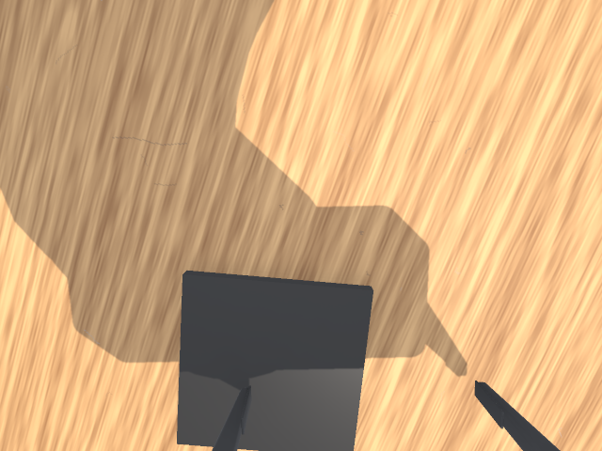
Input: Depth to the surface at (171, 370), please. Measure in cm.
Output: 13 centimetres
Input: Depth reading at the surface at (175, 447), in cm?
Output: 14 centimetres
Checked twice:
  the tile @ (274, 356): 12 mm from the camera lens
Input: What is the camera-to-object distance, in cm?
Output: That 12 mm doesn't fit this picture. I'd estimate 12 centimetres.
